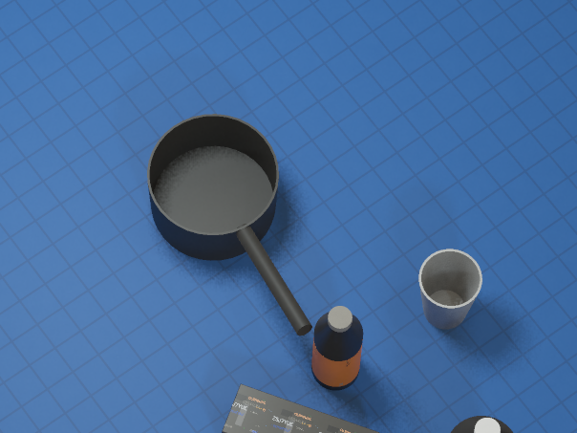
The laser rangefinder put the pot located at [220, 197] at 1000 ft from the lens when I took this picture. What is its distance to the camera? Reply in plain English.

1000 ft can't be right. It looks like about 13.5 ft.

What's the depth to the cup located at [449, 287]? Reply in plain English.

Roughly 13.3 ft from the viewpoint.

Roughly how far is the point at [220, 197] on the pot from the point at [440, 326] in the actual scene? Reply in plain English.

Roughly 1.1 ft.

